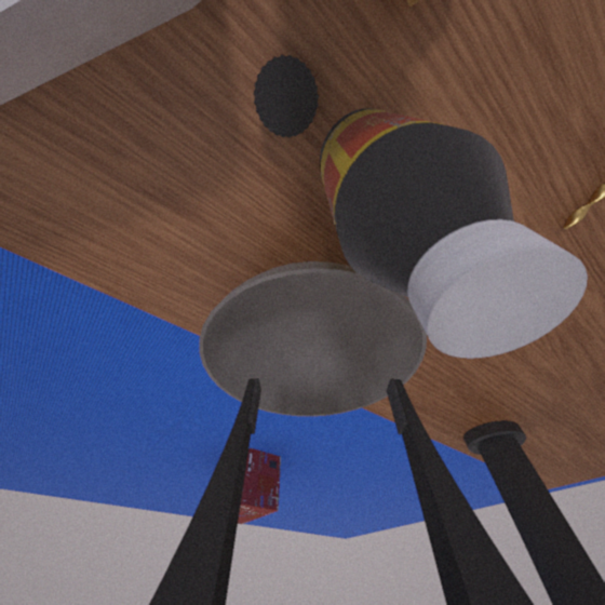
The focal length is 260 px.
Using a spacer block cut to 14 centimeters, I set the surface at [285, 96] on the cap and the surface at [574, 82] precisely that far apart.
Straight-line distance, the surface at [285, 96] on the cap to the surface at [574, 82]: 14 centimeters.
